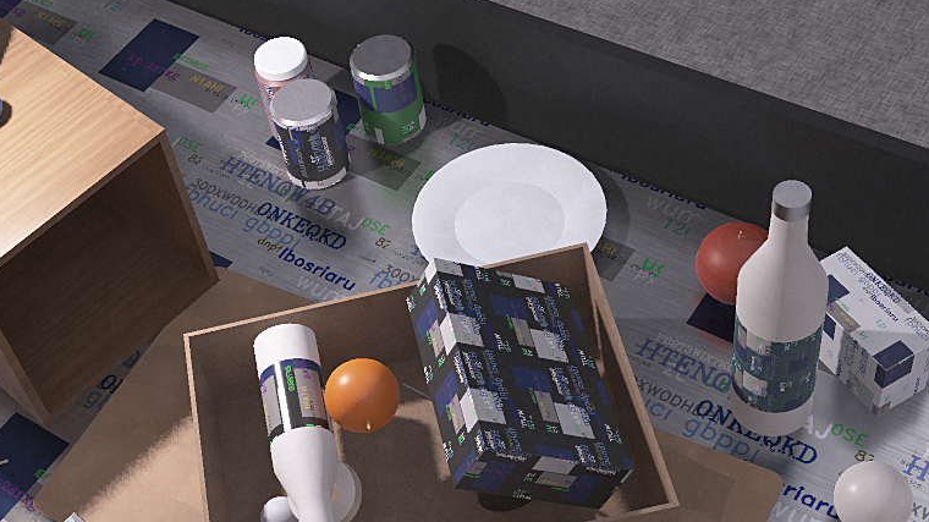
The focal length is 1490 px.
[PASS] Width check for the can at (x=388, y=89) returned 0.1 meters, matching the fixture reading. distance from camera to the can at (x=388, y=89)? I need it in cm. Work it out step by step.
Physical size = 10.0 cm, as given
Edges: (356, 95), (420, 84)
Size in pixels = √((420 − 356)² + (95 − 84)²) = 65 px
Distance from the camera = focal length × physical size ÷ size in pixels = 1490 × 10.0 ÷ 65 = 229.2 cm
